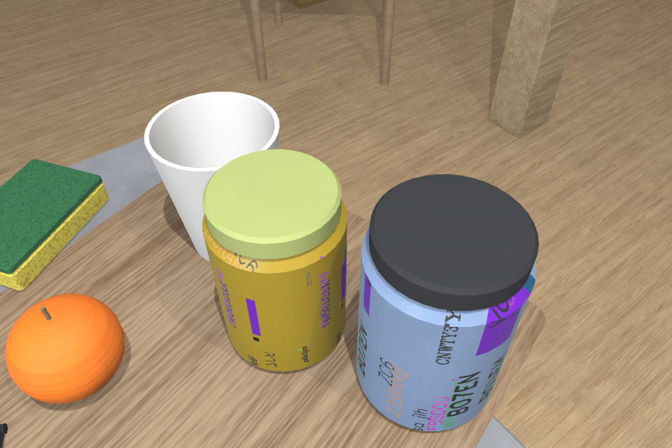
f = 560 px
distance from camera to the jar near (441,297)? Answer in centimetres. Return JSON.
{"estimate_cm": 23.5}
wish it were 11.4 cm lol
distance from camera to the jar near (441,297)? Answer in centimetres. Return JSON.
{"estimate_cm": 23.5}
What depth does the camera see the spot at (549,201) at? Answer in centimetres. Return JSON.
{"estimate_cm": 136.2}
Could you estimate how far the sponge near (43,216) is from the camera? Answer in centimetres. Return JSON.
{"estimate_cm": 41}
